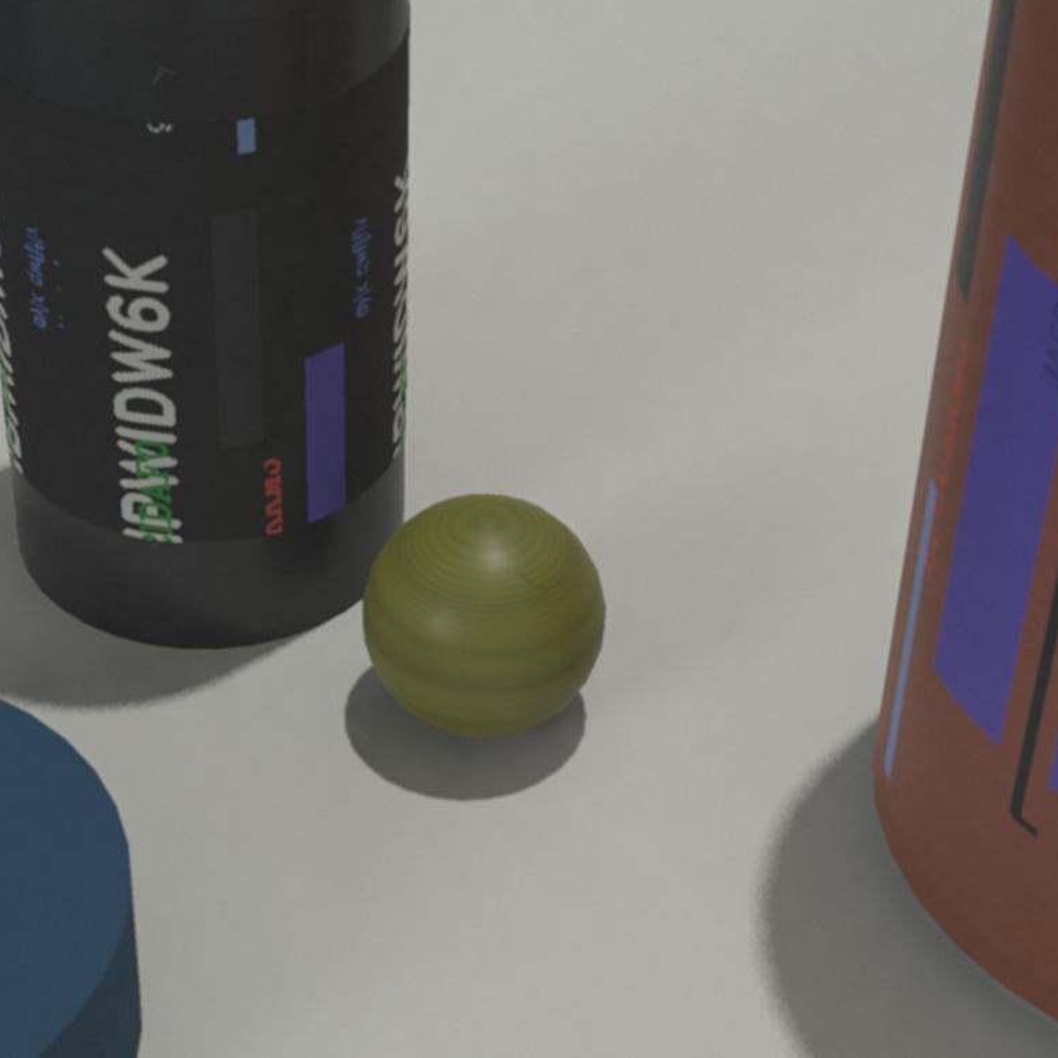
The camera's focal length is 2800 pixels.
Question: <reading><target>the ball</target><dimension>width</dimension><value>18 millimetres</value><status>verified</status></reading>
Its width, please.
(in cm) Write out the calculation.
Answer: True span = 1.8 cm (given)
No estimate is needed, so the answer is 1.8 cm.
